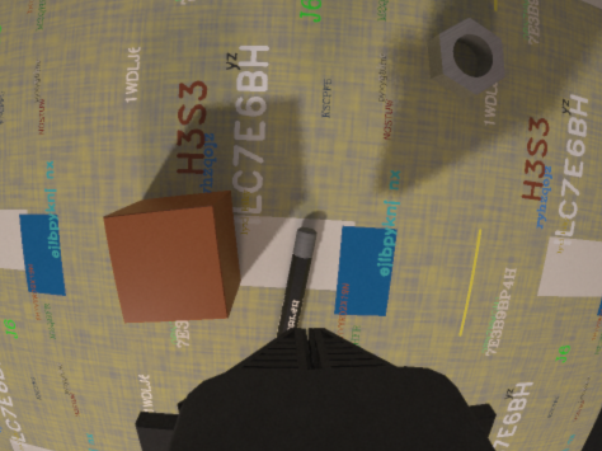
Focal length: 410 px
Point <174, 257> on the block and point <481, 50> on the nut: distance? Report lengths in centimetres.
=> Around 16.6 centimeters.
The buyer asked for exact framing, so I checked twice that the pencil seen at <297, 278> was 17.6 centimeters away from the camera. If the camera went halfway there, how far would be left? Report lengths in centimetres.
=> That would be 8.8 centimeters.
